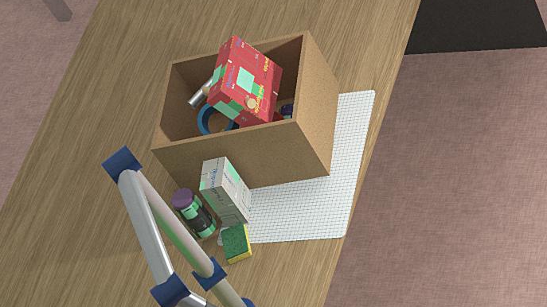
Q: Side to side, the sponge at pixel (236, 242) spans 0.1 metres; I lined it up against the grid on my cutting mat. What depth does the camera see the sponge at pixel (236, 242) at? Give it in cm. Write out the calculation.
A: Physical span ≈ 10.0 cm (your figure)
Opposite edges: (222, 245), (248, 240)
Span in pixels = sqrt((248 - 222)^2 + (245 - 240)^2) = 26 px
Focal length ≈ 1340 px
Depth = focal length * physical span / span in pixels = 1340 * 10.0 / 26 = 515.4 cm
